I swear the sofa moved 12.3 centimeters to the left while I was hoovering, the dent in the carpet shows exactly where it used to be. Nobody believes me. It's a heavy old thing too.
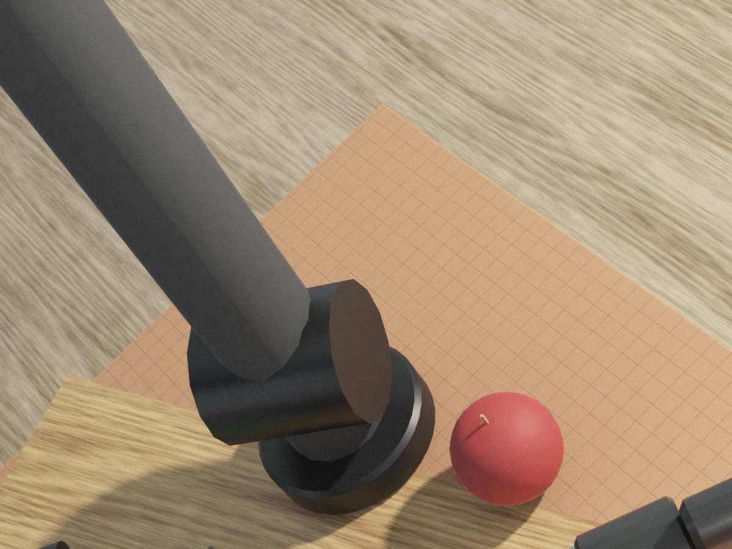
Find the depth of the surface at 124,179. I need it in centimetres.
111.8
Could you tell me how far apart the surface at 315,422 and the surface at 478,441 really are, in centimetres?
11.9
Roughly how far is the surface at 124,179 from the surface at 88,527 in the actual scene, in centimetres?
43.9
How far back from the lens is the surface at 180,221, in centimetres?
114.9
